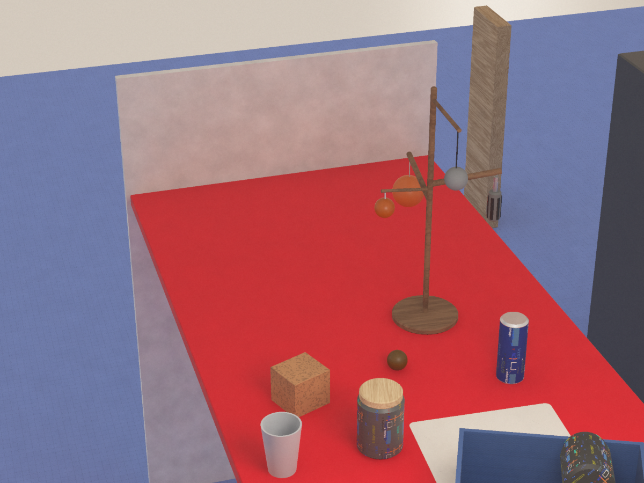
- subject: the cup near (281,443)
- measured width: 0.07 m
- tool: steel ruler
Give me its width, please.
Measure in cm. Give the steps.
Physical size = 7.0 cm (your figure)
There's nothing to calculate: the width is 7.0 cm.
